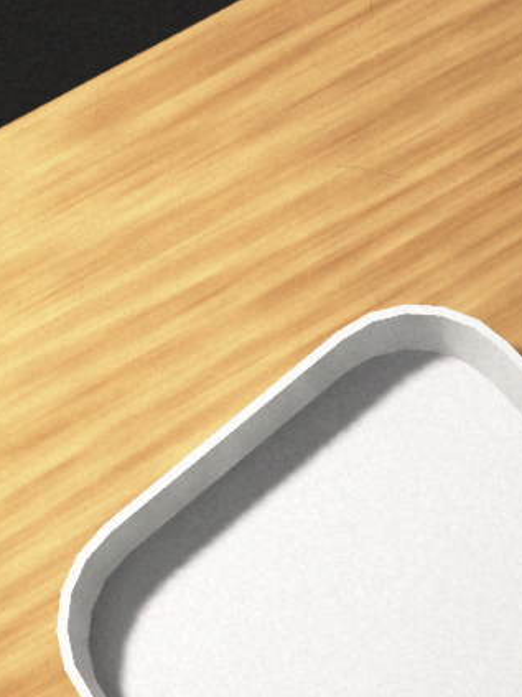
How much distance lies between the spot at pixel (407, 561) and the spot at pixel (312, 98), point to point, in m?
~0.206 meters
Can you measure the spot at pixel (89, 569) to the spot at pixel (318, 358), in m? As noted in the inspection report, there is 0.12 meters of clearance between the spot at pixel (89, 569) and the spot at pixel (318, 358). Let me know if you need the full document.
0.12 meters
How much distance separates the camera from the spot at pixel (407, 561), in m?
~0.598 meters
